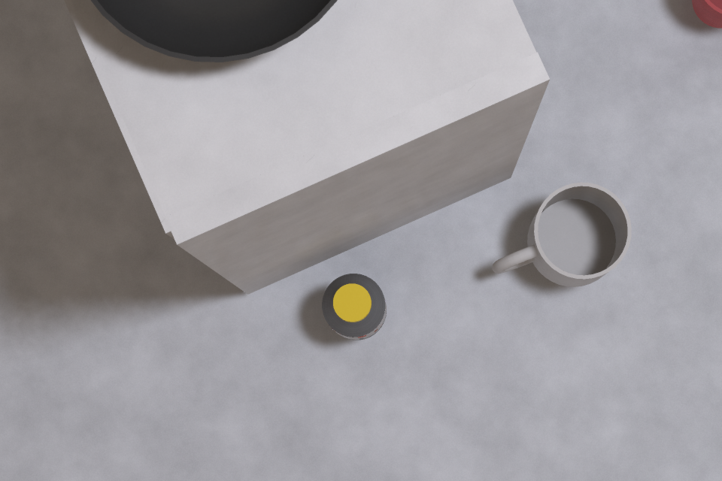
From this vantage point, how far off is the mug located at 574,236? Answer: 166.5 centimeters
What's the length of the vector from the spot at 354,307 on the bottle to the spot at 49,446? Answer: 30.5 centimeters
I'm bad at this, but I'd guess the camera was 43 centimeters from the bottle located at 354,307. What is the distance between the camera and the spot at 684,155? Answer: 167.2 centimeters
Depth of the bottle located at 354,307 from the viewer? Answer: 155.5 centimeters
